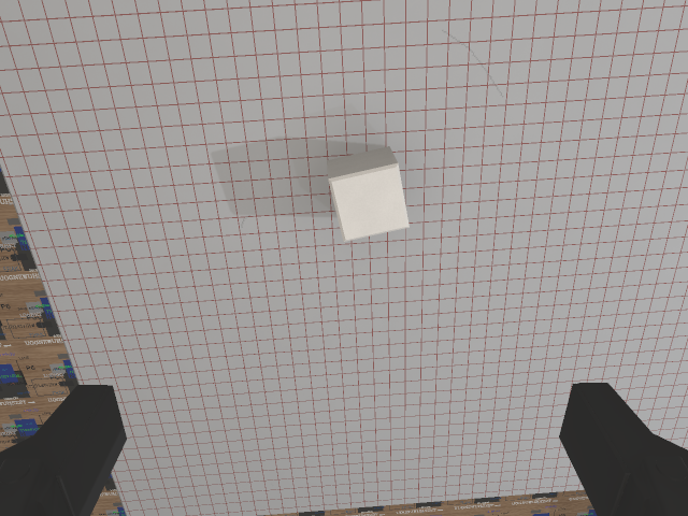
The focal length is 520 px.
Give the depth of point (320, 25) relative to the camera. Roughly 25.7 cm.
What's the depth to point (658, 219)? Roughly 31.5 cm.
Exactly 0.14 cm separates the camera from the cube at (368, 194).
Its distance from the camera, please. That 0.14 cm doesn't fit this picture. I'd estimate 26 cm.
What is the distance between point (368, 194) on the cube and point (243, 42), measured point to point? Roughly 9.8 cm.
